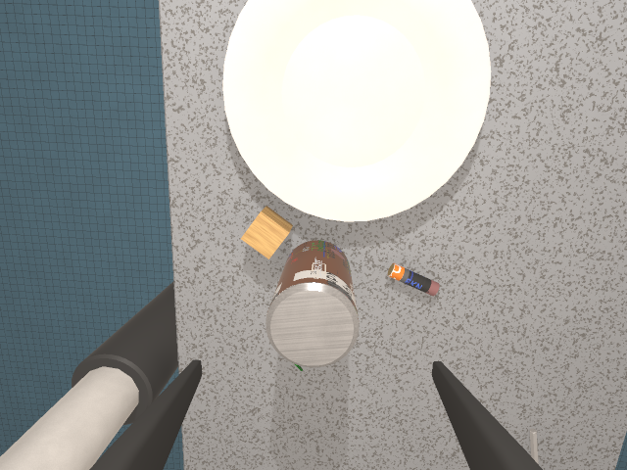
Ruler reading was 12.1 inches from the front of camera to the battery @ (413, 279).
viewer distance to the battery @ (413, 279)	12.1 inches
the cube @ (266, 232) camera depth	11.3 inches
